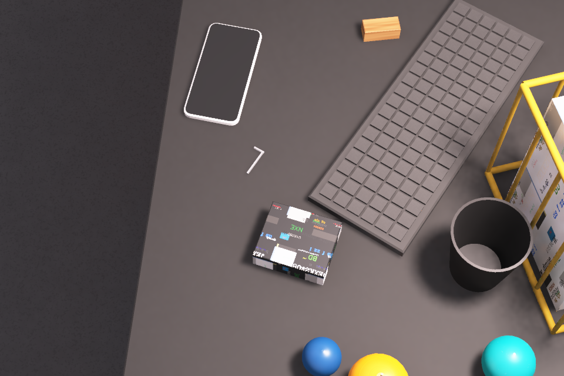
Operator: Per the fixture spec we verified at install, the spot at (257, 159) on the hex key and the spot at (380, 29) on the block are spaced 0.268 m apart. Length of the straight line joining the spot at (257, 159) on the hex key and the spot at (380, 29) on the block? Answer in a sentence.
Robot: It comes to 0.268 m.
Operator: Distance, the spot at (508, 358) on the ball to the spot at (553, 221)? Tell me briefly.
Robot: 0.172 m
